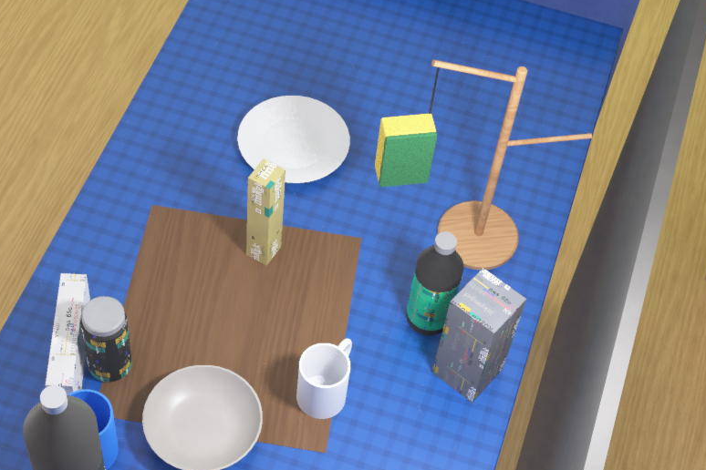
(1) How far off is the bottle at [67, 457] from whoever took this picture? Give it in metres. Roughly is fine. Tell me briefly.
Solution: Estimated at 1.6 m.
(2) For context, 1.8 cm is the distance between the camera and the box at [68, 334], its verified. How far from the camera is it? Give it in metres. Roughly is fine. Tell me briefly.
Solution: It looks closer to 1.8 m, so I'd double-check that 1.8 cm.
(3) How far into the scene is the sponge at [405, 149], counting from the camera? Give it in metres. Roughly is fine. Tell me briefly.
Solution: The sponge at [405, 149] sits about 1.8 m away.
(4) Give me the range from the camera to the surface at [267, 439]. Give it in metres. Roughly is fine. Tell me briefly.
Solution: It's roughly 1.9 m from the lens.
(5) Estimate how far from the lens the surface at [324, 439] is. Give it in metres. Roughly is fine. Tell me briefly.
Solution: 1.9 m.
